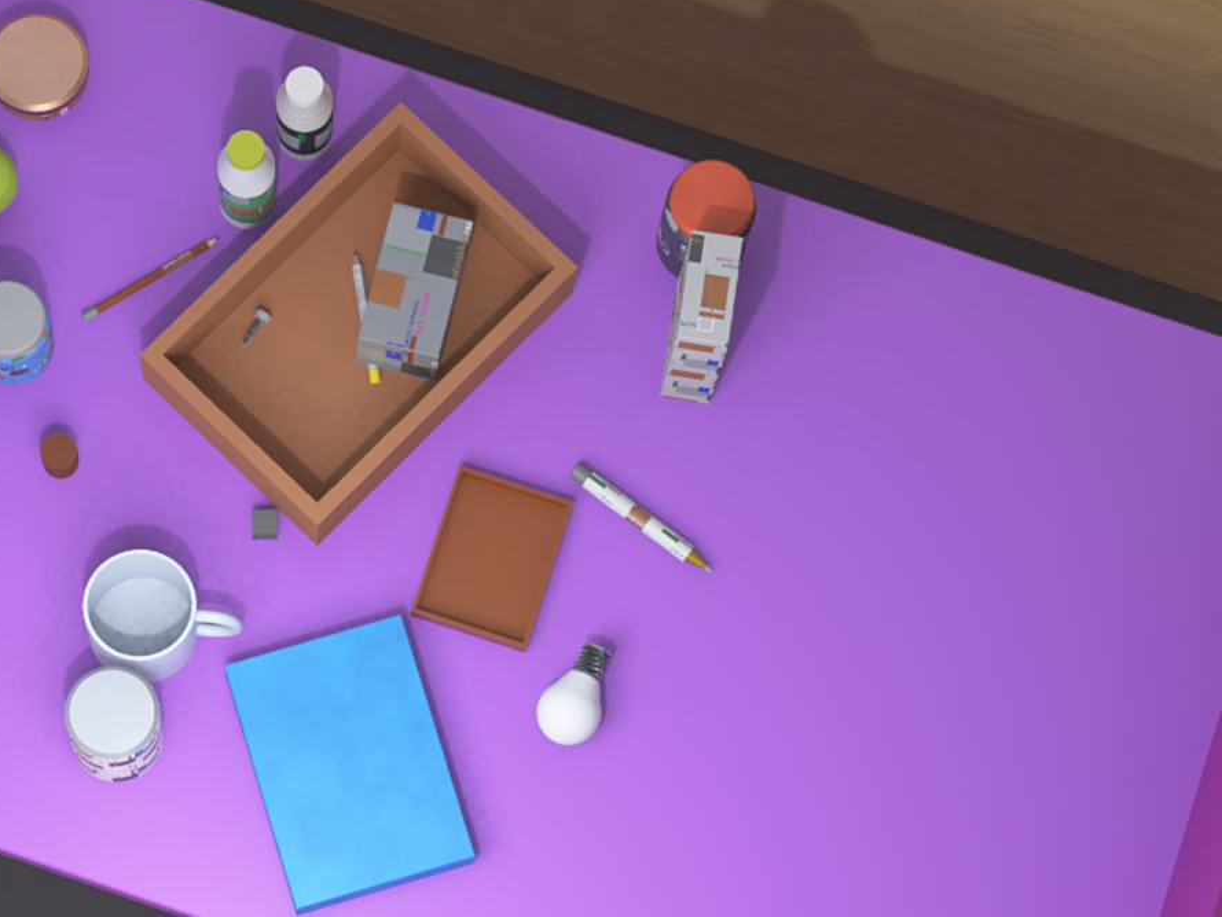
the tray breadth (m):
0.1
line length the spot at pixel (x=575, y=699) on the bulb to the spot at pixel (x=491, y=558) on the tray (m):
0.15
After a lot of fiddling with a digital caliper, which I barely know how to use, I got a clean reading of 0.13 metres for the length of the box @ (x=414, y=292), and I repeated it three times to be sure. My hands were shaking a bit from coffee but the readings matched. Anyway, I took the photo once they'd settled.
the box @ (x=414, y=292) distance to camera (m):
3.57
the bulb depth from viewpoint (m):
3.52
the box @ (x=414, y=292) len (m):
0.13
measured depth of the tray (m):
3.6
